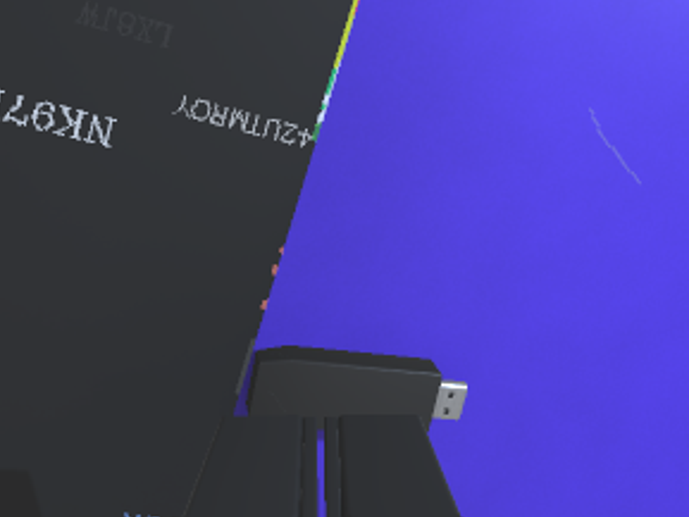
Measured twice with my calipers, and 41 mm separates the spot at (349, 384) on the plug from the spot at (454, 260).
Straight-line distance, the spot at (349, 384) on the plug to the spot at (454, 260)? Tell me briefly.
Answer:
That's given as 41 mm.
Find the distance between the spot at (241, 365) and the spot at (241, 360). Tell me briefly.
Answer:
Straight line: 1 mm.
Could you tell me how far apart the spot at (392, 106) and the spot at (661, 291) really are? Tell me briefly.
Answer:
It comes to 95 mm.
